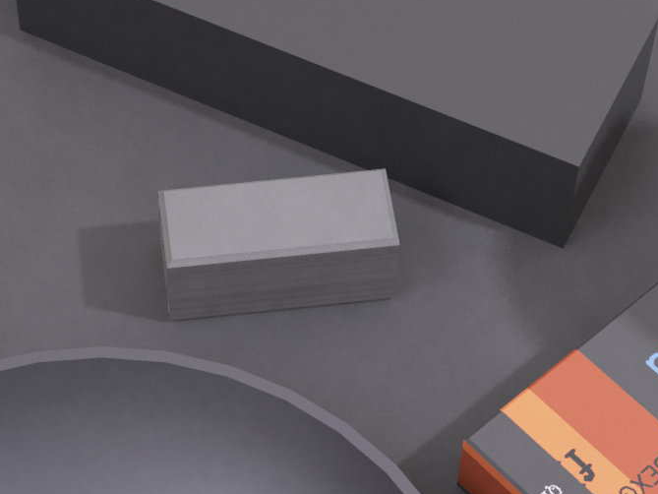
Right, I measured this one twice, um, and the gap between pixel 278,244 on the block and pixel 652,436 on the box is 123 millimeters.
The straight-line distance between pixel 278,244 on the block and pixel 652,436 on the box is 123 millimeters.
